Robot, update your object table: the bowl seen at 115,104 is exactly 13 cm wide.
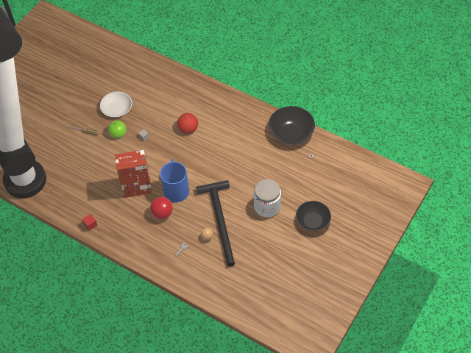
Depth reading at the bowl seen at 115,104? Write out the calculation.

True size = 13.0 cm, as given
Endpoints: (100, 104), (131, 104)
Size in pixels = 131 − 100 = 31 px
Focal length ≈ 840 px
Distance = focal length × true size / size in pixels = 840 × 13.0 / 31 = 352.3 cm
